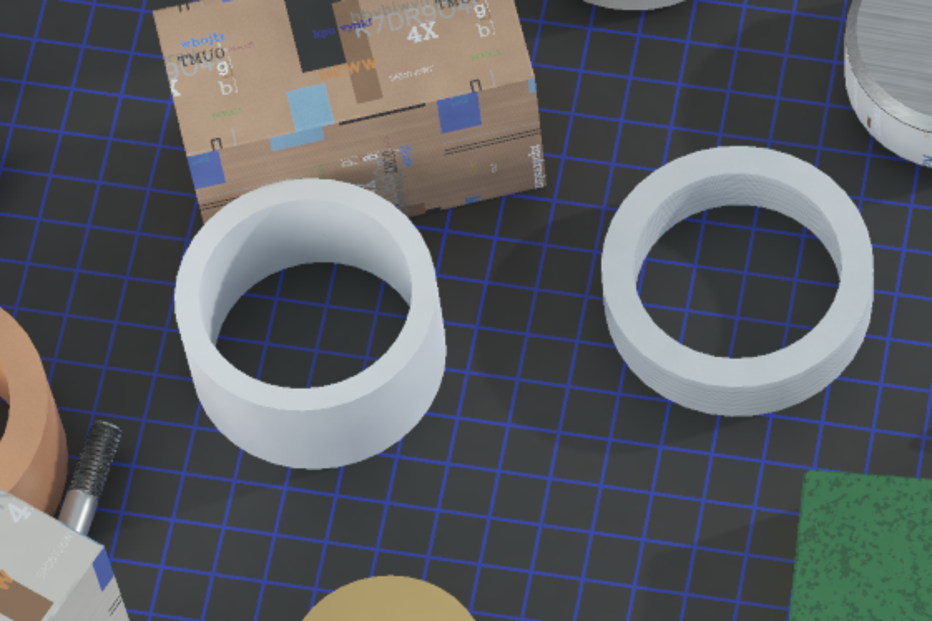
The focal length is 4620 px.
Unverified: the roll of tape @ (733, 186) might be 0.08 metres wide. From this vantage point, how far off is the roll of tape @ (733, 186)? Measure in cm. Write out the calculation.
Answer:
Physical size ≈ 9.8 cm
Endpoints: (602, 281), (873, 281)
Size in pixels = 873 − 602 = 271 px
Distance from the camera = focal length × physical size ÷ size in pixels = 4620 × 9.8 ÷ 271 = 167.1 cm
